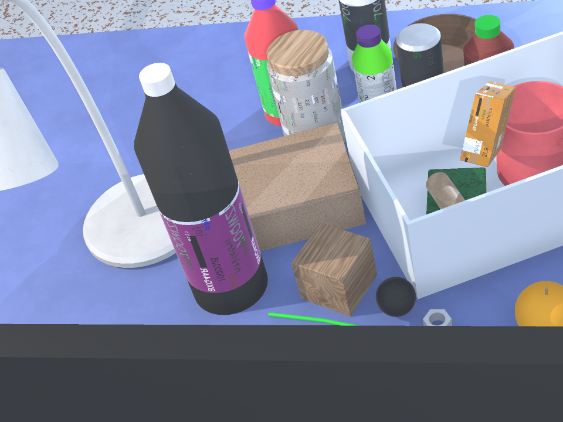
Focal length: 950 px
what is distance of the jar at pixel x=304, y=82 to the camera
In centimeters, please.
~112cm
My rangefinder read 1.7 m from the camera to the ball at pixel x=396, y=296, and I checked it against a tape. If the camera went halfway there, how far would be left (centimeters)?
85cm
